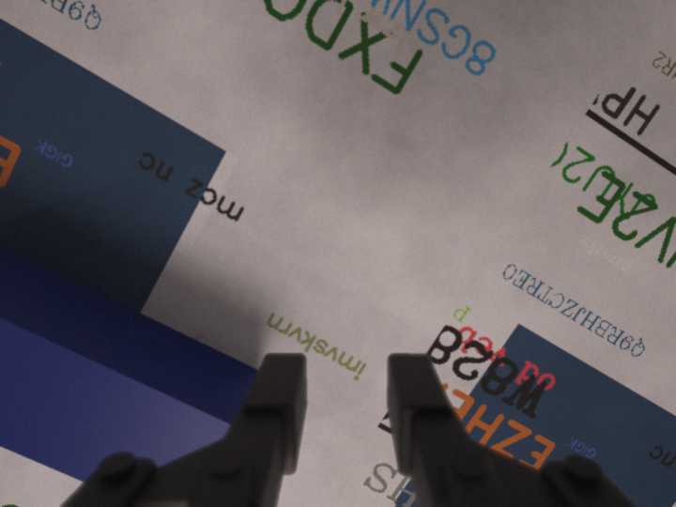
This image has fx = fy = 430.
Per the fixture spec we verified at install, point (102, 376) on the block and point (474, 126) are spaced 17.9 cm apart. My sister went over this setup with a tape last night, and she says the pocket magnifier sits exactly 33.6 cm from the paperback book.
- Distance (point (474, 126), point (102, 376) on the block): 17.9 cm
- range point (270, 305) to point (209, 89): 9.8 cm
